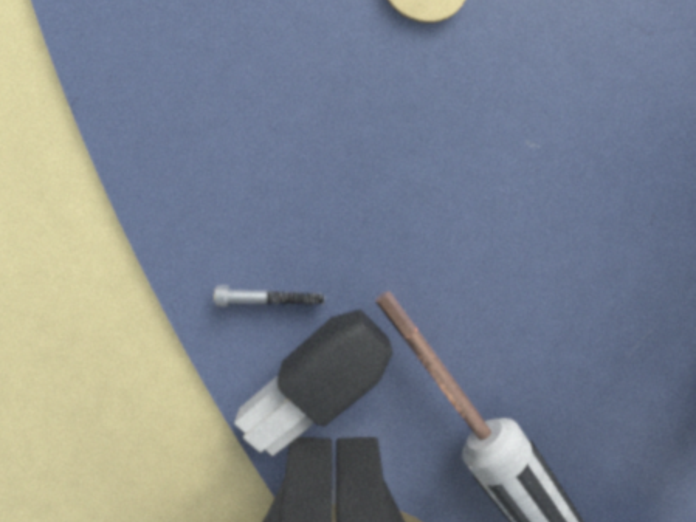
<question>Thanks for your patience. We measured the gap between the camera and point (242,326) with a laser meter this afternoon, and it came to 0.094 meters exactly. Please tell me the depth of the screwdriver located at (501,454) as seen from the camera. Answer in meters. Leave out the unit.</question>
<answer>0.087</answer>
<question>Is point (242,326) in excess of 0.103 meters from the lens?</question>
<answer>no</answer>
